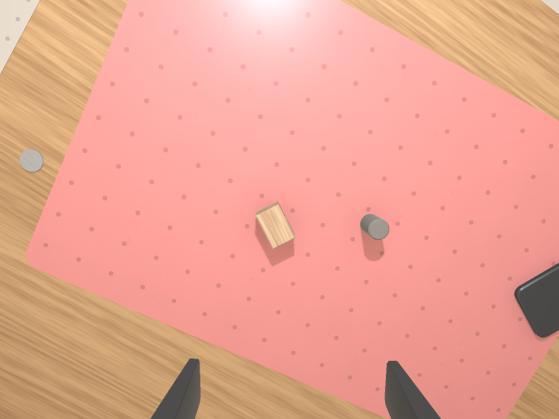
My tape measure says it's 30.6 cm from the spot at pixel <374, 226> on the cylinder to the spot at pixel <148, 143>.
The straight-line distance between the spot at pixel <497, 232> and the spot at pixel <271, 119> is 34.7 cm.
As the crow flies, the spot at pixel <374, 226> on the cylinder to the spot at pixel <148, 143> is 30.6 cm.
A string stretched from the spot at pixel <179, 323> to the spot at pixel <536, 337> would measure 51.4 cm.
